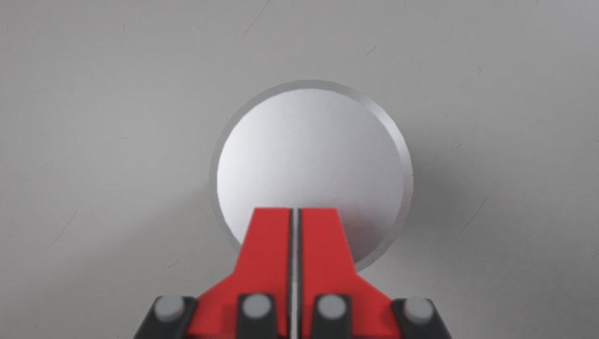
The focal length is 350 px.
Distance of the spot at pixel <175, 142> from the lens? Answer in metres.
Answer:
0.24 meters
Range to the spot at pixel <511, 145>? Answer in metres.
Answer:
0.23 meters
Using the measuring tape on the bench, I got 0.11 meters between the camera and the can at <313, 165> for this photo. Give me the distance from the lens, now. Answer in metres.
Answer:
0.11 meters
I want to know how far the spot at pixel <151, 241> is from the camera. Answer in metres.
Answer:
0.24 meters
